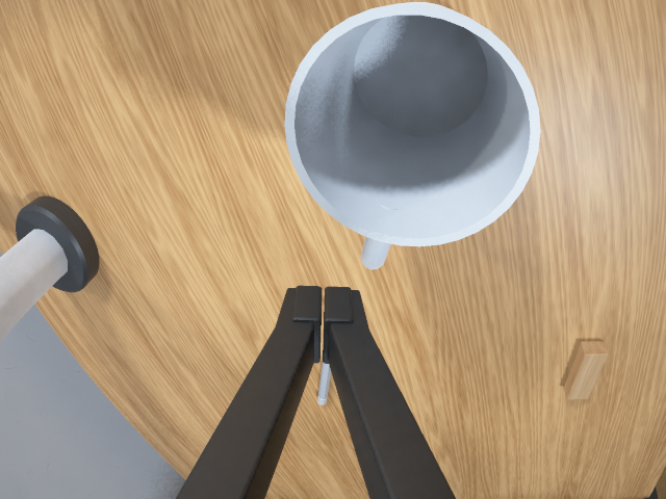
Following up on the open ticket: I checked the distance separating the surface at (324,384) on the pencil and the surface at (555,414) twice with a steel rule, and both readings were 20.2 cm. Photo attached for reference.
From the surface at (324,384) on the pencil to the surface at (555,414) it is 20.2 cm.
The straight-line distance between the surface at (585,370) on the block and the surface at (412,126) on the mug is 21.5 cm.
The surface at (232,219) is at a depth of 28.1 cm.
